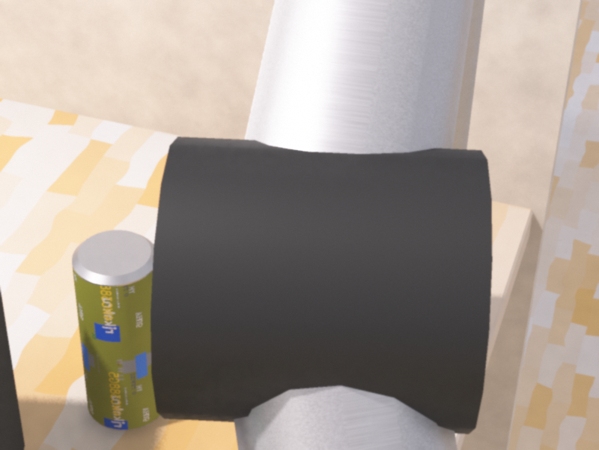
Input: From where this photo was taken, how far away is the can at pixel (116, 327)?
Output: Close to 835 mm.
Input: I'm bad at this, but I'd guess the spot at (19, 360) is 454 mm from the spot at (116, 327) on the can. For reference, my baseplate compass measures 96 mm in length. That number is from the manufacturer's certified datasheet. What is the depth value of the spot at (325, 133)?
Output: Close to 375 mm.
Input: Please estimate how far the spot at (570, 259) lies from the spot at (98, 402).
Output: Somewhere around 1443 mm.
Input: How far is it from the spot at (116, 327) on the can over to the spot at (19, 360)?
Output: Around 144 mm.
